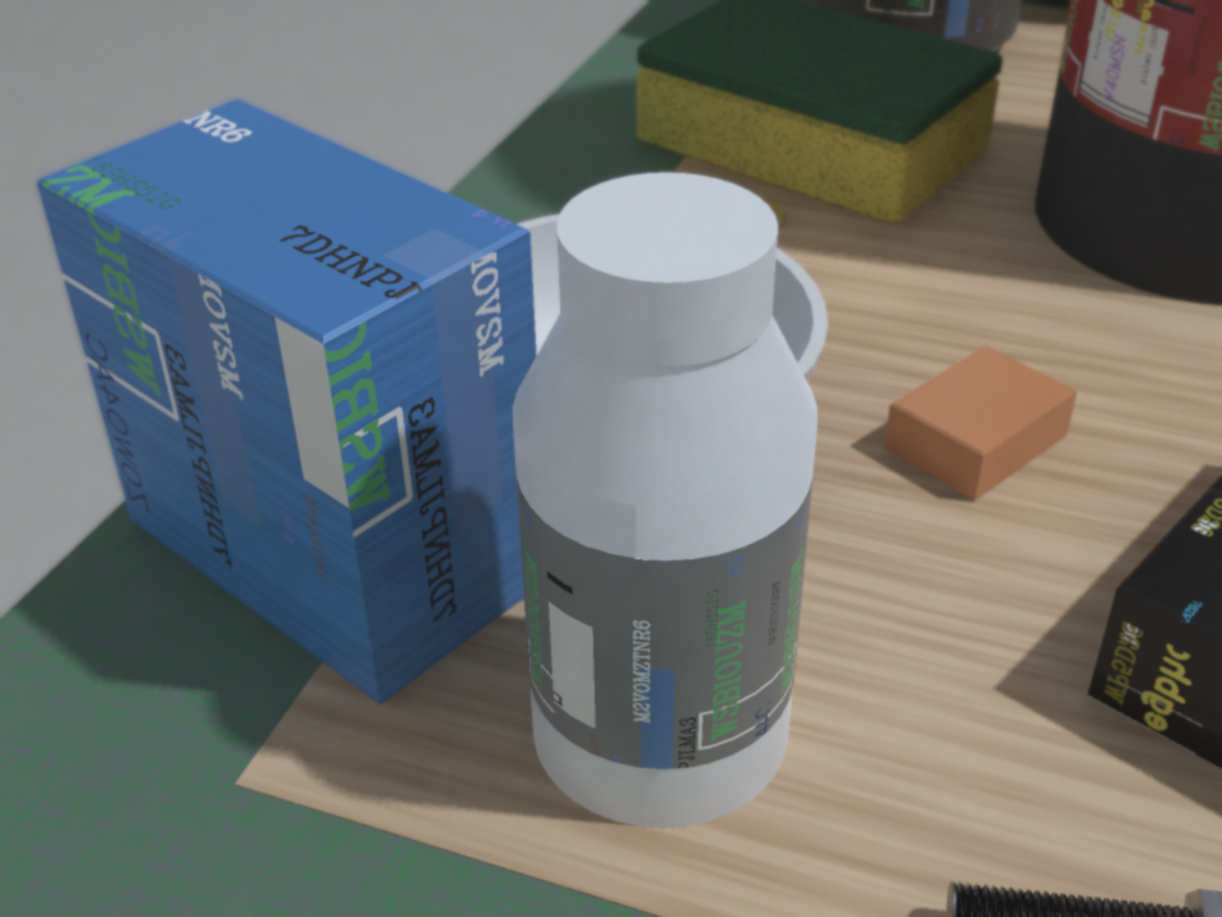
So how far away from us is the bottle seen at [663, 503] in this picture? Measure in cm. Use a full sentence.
The distance from the camera to the bottle seen at [663, 503] is 20.2 centimetres.
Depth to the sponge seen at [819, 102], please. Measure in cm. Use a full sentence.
The distance from the camera to the sponge seen at [819, 102] is 39.5 centimetres.
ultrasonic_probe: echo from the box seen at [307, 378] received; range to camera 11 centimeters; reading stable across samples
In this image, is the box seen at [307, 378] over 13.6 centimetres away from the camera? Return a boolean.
false
